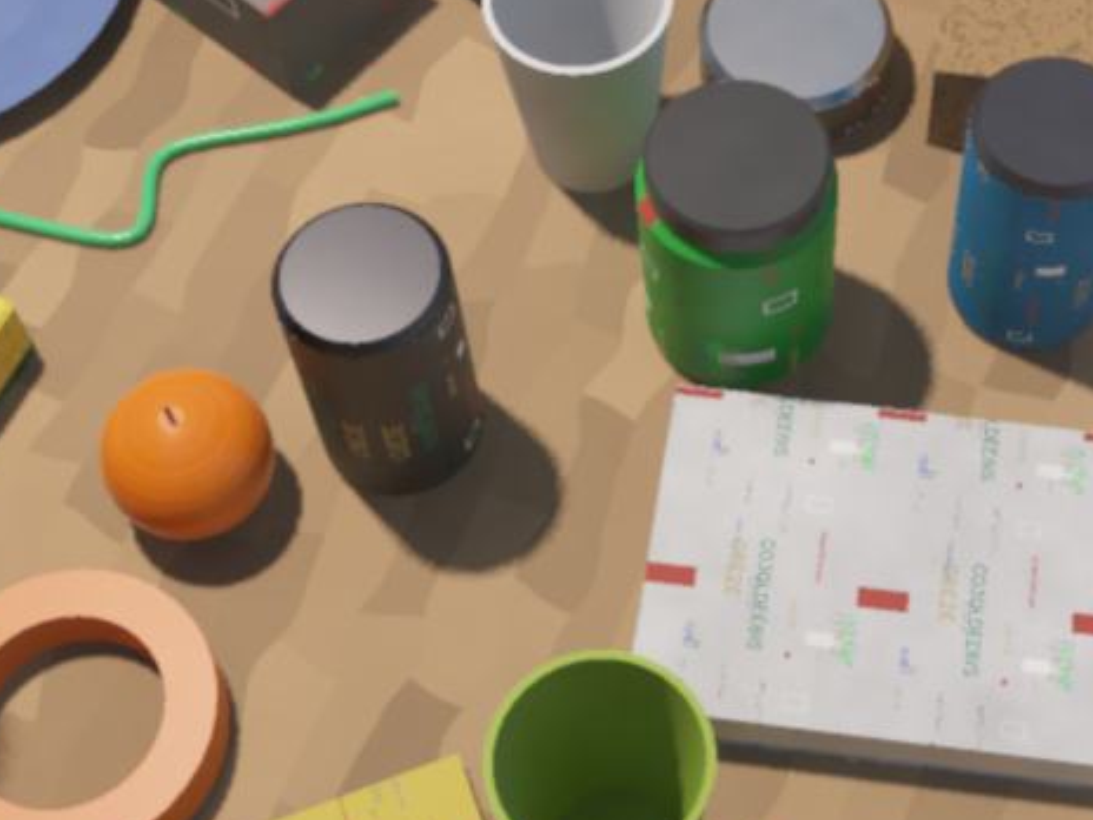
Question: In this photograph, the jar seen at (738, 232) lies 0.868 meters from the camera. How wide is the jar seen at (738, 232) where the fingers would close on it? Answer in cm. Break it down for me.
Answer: Distance from the camera: about 86.8 cm (given)
Edge pixels: (639, 234), (835, 234)
Size in pixels = 835 - 639 = 196 px
Focal length: about 2310 px
Real size = distance from the camera * size in pixels / focal length = 86.8 * 196 / 2310 = 7.4 cm
